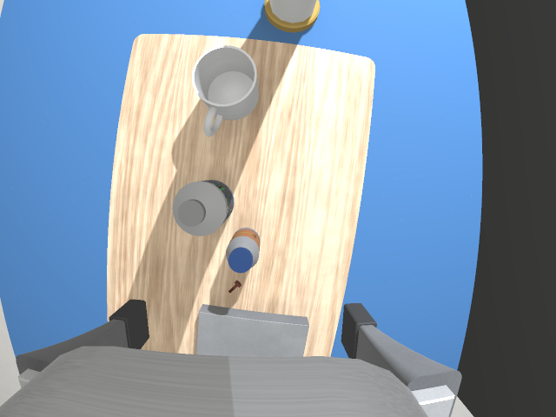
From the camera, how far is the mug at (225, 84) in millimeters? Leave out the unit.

492

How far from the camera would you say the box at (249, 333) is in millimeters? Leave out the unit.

503

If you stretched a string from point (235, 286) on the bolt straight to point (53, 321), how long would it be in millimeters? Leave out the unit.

388

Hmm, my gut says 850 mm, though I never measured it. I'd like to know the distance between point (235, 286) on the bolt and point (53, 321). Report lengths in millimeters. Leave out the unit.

388

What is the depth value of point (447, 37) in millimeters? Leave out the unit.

499

